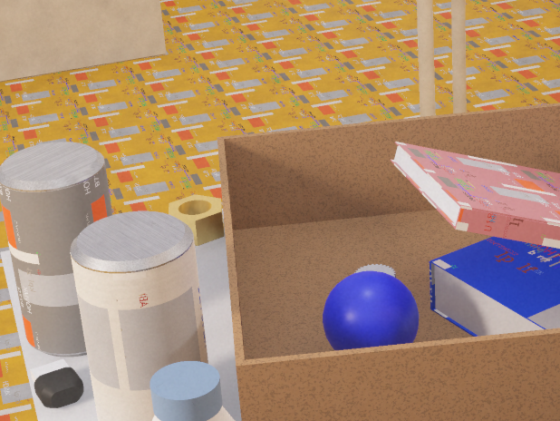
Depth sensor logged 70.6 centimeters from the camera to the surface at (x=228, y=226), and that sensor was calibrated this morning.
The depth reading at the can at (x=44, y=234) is 68.6 centimeters.
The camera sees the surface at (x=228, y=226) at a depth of 70.6 centimeters.
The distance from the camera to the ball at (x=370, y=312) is 66 centimeters.
